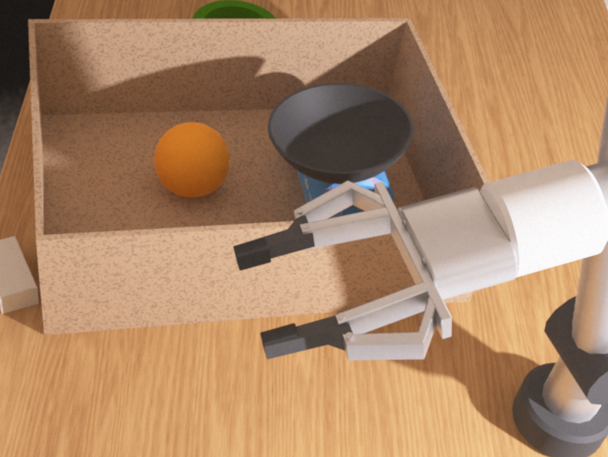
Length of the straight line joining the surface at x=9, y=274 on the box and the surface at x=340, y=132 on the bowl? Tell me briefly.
Roughly 33.9 cm in a straight line.
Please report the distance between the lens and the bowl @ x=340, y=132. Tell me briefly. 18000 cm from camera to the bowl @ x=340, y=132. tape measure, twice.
I think there's been a mix-up: it looks like 95.4 cm, not 18000 cm.
